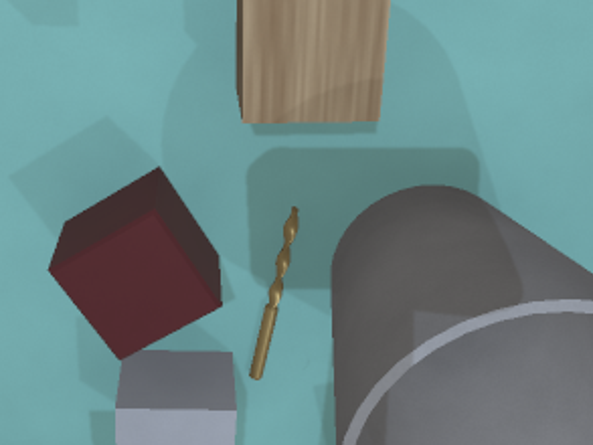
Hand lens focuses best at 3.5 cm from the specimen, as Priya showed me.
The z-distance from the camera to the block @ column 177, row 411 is 25.4 cm.
